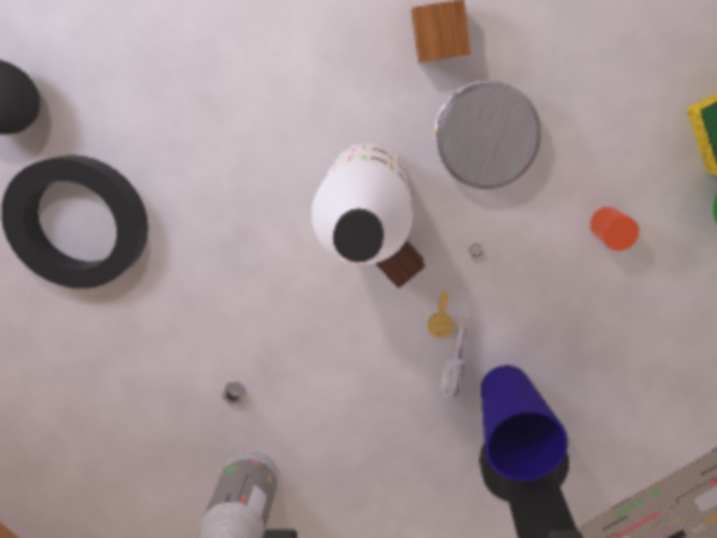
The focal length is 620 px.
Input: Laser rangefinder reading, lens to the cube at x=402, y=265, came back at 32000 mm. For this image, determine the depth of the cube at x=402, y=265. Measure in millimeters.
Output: Roughly 532 mm. The 32000 mm figure must have the wrong number or unit.
